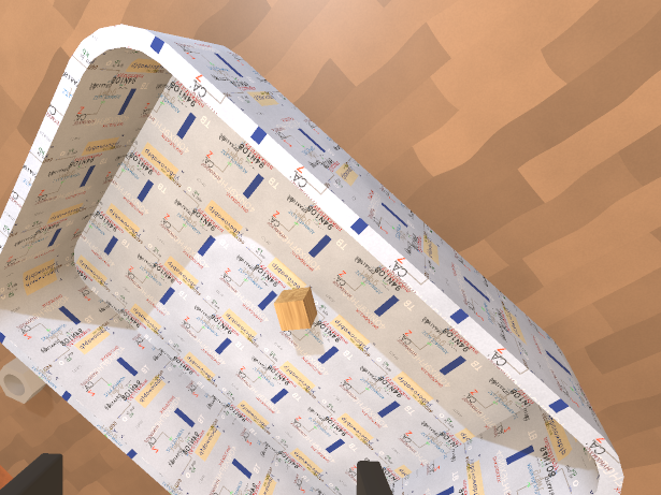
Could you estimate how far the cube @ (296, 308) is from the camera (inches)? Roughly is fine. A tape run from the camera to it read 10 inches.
10 inches.

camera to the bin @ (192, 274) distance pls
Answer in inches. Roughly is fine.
11 inches.

